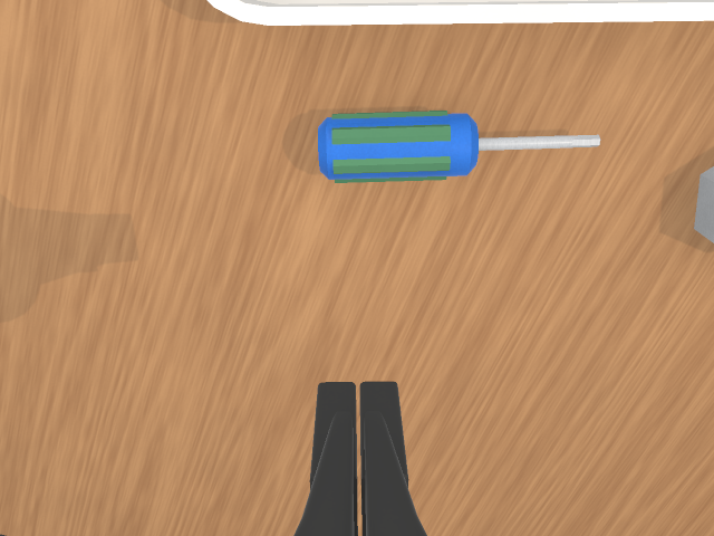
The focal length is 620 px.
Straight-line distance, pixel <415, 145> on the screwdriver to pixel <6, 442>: 23.4 cm.
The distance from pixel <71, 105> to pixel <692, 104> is 22.5 cm.
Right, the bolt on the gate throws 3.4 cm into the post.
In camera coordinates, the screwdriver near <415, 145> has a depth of 20.8 cm.
